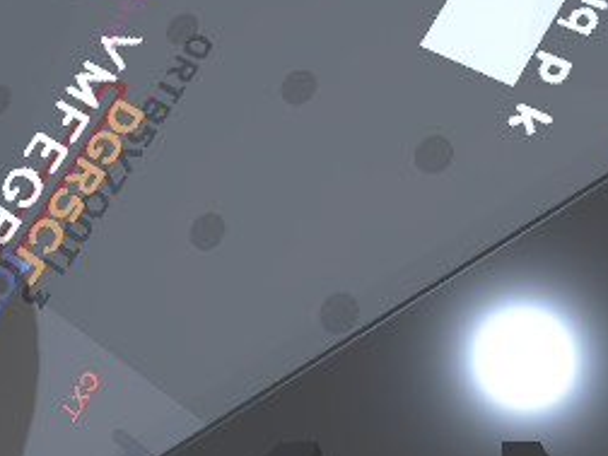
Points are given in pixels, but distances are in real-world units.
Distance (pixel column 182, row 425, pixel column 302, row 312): 3.2 centimetres
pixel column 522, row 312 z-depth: 13.6 centimetres
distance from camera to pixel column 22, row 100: 21.3 centimetres
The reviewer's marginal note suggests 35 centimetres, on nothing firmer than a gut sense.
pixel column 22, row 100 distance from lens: 21.3 centimetres
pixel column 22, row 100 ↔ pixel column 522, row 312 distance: 13.3 centimetres
